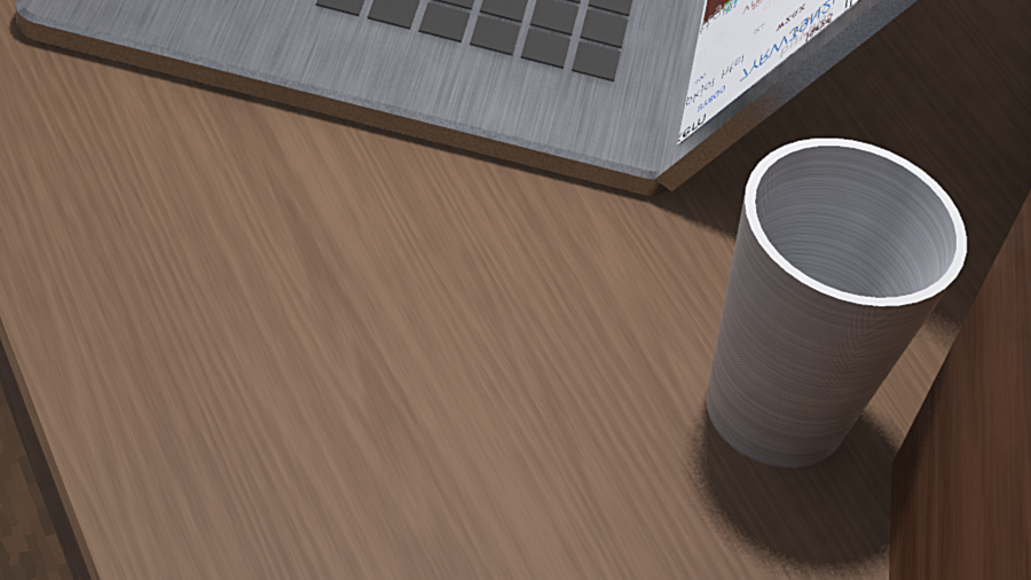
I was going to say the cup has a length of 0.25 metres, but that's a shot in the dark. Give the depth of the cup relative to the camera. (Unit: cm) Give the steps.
True size ~ 10.5 cm
Opposite edges: (714, 426), (900, 157)
Size in pixels = sqrt((900 - 714)**2 + (426 - 157)**2) = 327 px
Focal length ~ 2020 px
Distance from the camera = focal length * true size / size in pixels = 2020 * 10.5 / 327 = 64.9 cm
